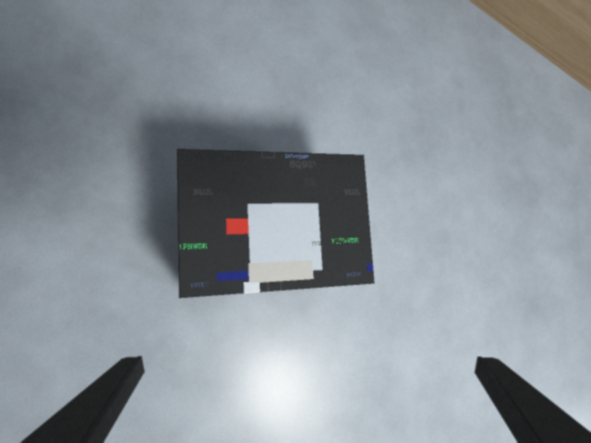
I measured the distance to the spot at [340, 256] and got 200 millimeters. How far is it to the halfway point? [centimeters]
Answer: 10
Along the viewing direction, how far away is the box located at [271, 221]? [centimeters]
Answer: 19.2
